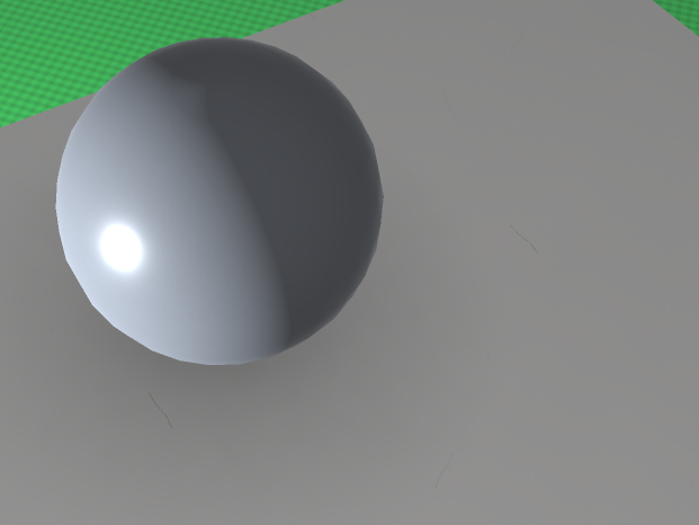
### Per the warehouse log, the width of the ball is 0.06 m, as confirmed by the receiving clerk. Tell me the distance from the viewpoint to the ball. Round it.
0.2 m

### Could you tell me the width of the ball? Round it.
0.06 m

